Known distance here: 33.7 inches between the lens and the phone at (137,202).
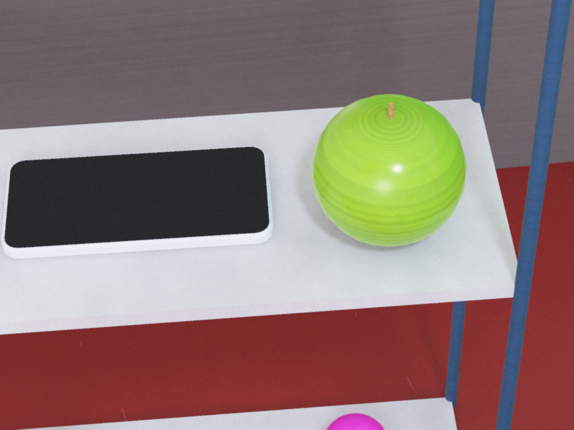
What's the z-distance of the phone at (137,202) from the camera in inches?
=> That's given as 33.7 inches.
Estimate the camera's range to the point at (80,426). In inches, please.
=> 44.6 inches.
